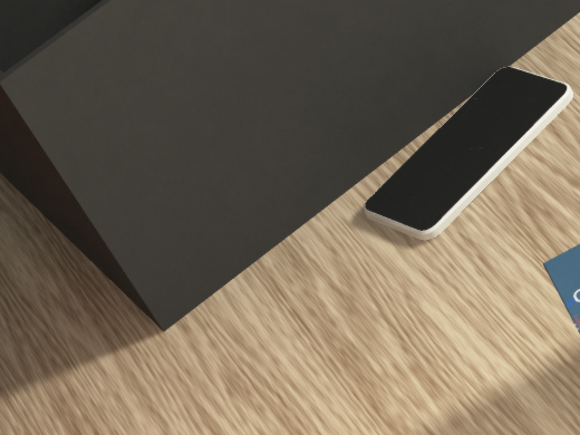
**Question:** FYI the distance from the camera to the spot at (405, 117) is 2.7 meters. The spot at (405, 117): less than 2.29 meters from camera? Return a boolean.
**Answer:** false

